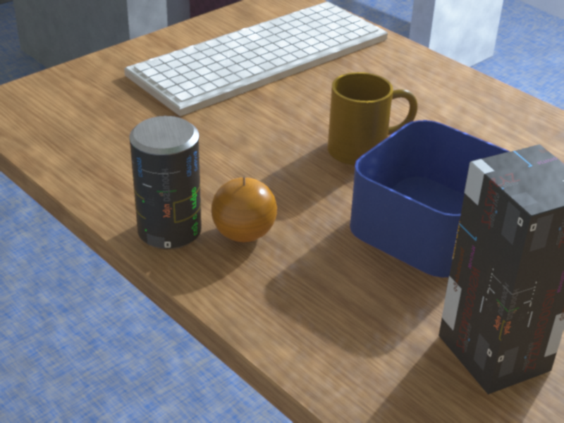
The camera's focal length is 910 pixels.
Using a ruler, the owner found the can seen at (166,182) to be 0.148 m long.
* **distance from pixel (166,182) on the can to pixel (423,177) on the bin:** 0.353 m
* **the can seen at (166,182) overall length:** 0.148 m
